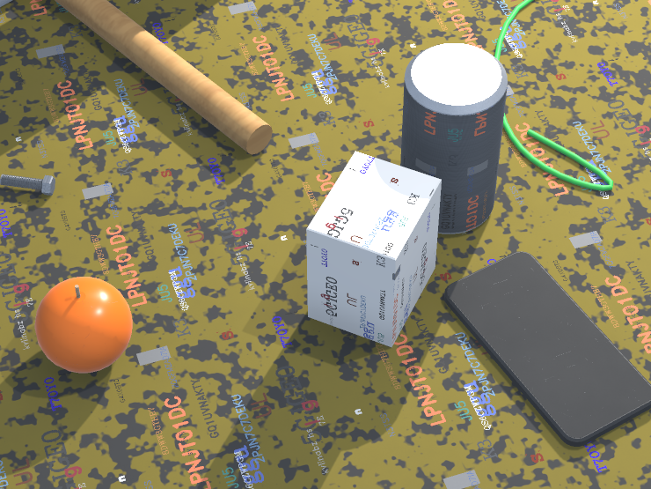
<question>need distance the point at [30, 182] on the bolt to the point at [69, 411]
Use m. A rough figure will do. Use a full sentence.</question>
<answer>The direct distance between the point at [30, 182] on the bolt and the point at [69, 411] works out to 0.19 m.</answer>
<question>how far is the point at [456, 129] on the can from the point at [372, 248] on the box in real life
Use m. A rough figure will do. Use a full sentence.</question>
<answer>Measured in 3D, the distance from the point at [372, 248] on the box to the point at [456, 129] on the can is 0.1 m.</answer>
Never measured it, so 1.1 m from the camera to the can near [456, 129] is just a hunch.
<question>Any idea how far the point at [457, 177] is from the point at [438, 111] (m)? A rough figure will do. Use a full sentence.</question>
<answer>A string stretched from the point at [457, 177] to the point at [438, 111] would measure 0.06 m.</answer>
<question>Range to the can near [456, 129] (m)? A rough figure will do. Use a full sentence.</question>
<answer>The depth of the can near [456, 129] is 1.04 m.</answer>
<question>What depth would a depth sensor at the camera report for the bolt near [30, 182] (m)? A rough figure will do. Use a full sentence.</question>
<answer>Seen from the camera, the bolt near [30, 182] lies at a depth of 1.14 m.</answer>
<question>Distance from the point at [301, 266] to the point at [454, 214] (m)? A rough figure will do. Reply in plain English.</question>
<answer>Straight-line distance, the point at [454, 214] to the point at [301, 266]: 0.11 m.</answer>
